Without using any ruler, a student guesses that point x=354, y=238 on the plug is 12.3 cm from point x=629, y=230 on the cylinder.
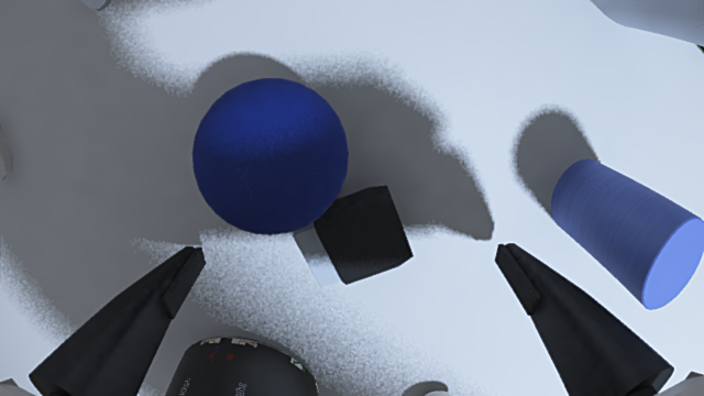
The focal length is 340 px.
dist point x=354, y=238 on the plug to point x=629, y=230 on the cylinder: 8.8 cm
